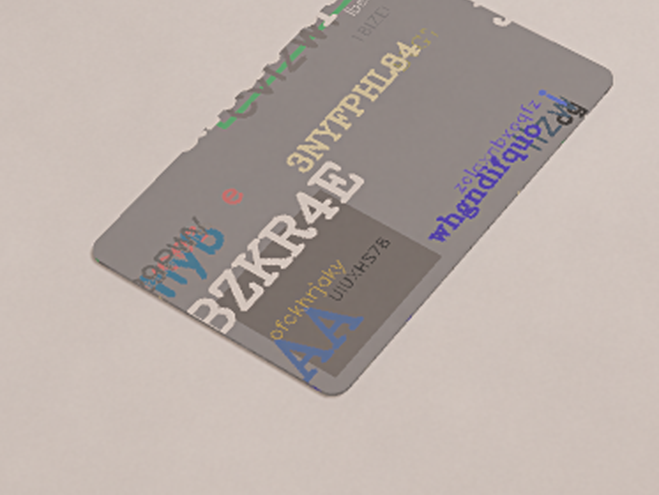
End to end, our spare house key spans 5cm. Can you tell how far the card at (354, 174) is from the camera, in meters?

Measured from the camera, the card at (354, 174) is 0.481 m away.

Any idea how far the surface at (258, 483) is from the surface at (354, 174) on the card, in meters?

The straight-line distance between the surface at (354, 174) on the card and the surface at (258, 483) is 0.065 m.

